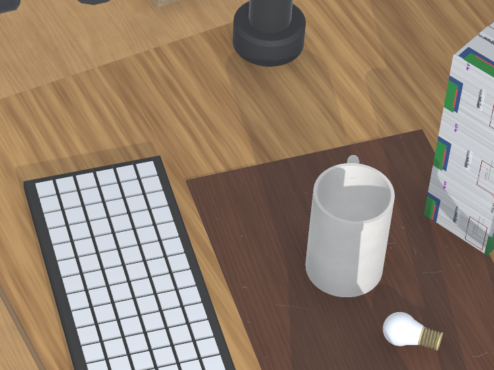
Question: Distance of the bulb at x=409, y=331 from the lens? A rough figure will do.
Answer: 145 centimeters

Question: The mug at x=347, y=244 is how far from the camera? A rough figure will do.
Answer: 144 centimeters

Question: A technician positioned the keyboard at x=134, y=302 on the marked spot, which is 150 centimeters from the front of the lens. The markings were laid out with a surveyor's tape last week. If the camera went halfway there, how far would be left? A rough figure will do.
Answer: 75 centimeters

